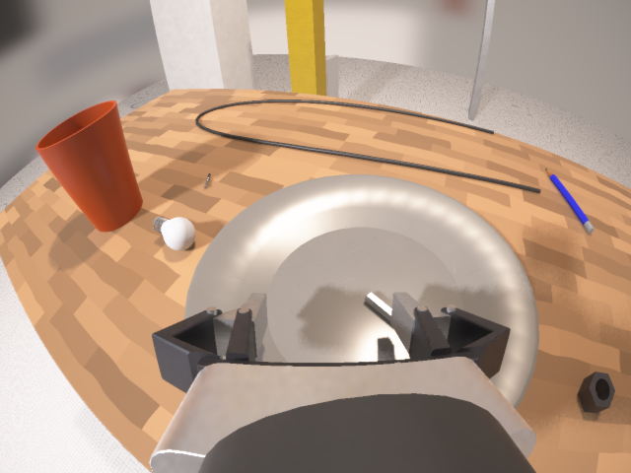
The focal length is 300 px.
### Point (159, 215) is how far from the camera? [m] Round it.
0.27 metres.

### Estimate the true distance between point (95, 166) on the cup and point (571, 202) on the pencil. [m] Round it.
0.49 metres.

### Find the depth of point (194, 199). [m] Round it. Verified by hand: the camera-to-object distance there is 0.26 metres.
0.26 metres.

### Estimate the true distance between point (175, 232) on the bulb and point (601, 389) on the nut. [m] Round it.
0.32 metres.

